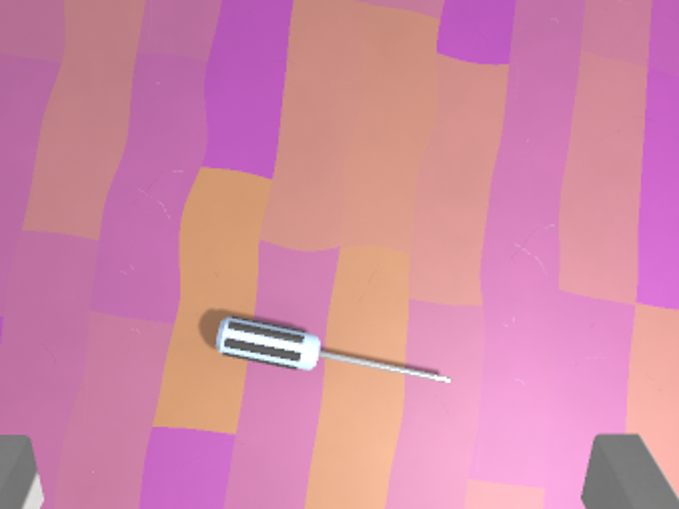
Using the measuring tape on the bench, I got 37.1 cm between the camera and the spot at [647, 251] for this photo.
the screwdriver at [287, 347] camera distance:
32.9 cm
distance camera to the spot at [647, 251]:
37.1 cm
